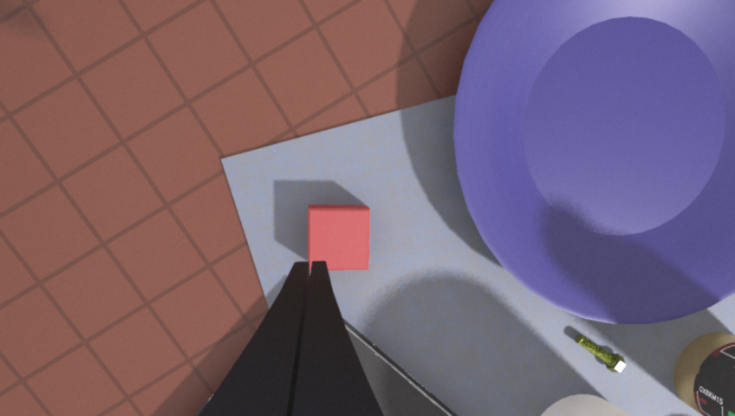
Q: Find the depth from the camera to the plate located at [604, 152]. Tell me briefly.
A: 0.25 m, roughly.
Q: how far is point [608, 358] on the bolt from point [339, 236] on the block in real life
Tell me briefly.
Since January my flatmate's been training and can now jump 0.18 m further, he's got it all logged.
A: Somewhere around 0.173 m.
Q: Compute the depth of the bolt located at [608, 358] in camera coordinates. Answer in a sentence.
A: It's roughly 0.262 m from the lens.
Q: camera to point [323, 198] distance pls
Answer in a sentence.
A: It's about 0.24 m away.
